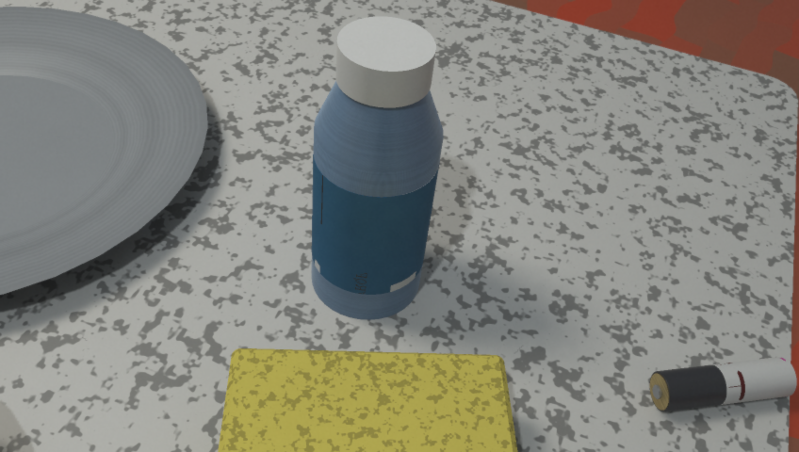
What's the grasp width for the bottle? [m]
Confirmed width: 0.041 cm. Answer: Roughly 0.041 metres. The 0.041 cm figure must have the wrong number or unit.
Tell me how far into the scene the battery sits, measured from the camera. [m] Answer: 0.278 metres
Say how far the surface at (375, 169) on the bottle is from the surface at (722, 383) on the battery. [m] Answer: 0.144 metres
